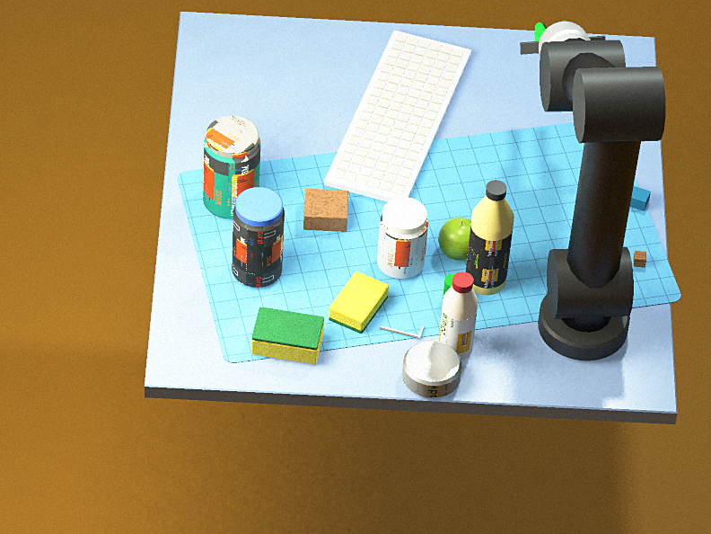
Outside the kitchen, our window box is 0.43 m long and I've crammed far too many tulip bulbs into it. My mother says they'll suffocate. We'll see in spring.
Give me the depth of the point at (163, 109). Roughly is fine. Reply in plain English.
I'd estimate 5.8 m.

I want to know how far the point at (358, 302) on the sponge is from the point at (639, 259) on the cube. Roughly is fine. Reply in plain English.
About 0.4 m apart.

